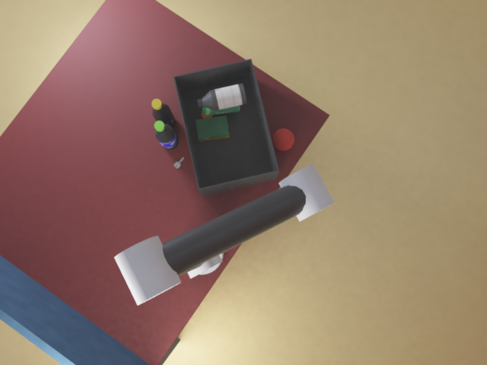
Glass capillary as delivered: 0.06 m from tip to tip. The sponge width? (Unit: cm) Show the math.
Distance ≈ 175.3 cm
Opposite edges: (211, 118), (214, 139)
Span in pixels = sqrt((214 - 211)^2 + (139 - 118)^2) = 21 px
Focal length ≈ 510 px
Physical span = distance * span in pixels / focal length = 175.3 * 21 / 510 = 7.2 cm
